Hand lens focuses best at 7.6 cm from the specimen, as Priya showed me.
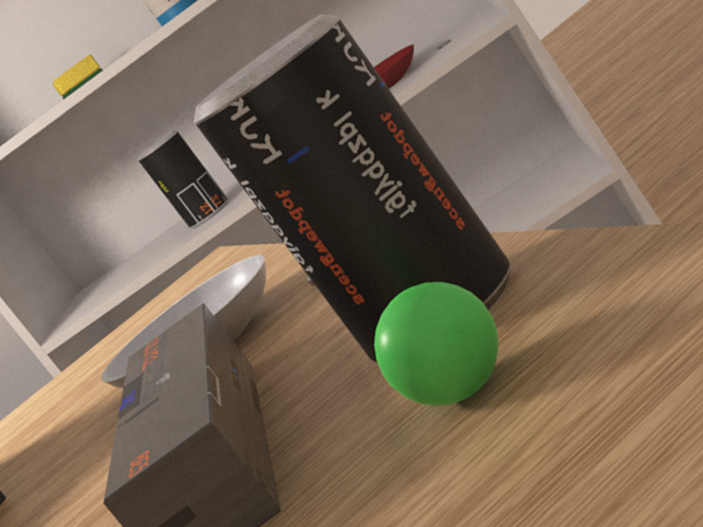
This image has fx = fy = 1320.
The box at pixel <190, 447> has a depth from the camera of 43.7 cm.
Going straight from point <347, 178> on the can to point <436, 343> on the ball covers 8.6 cm.
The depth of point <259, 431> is 51.6 cm.
